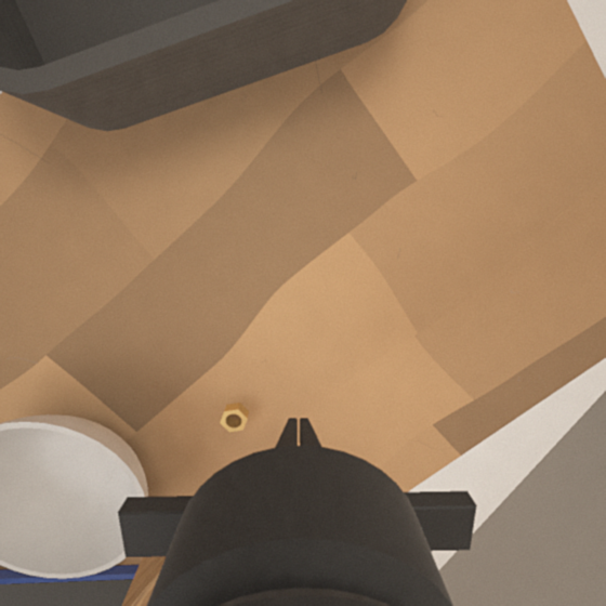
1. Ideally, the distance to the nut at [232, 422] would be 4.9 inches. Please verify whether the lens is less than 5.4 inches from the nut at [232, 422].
No
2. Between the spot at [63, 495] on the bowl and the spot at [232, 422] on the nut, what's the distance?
Around 4.2 inches, point to point.
